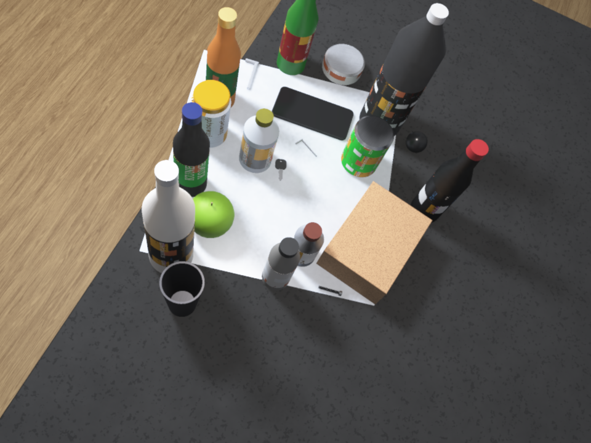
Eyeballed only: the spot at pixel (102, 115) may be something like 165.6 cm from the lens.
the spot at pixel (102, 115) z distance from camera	207.3 cm
